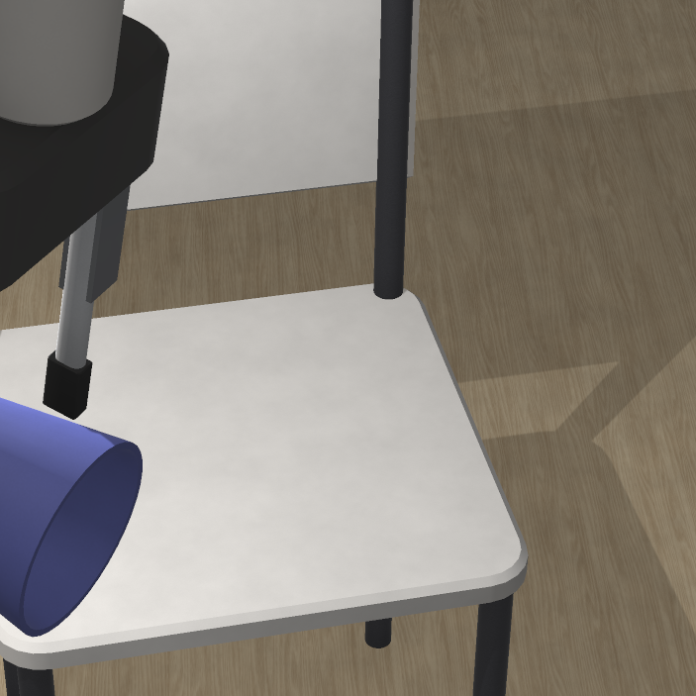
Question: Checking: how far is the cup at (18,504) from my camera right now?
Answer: Roughly 32.7 inches from the viewpoint.

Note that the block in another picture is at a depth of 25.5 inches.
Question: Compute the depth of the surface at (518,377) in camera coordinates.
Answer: The camera is 109.6 inches from the surface at (518,377).

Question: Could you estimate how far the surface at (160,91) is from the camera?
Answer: 31 inches.

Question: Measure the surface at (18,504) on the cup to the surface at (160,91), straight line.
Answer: 6.4 inches

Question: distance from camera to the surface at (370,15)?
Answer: Close to 77.2 inches.

